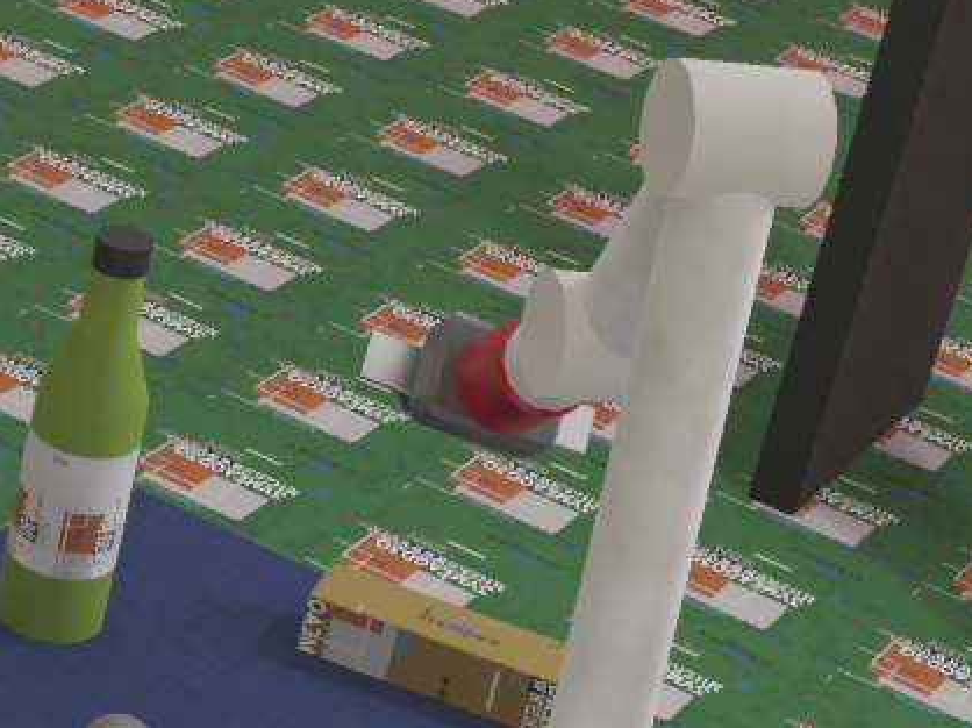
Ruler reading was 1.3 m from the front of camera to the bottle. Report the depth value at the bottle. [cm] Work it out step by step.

Distance: about 130.0 cm, as given
So the depth is 130.0 cm.
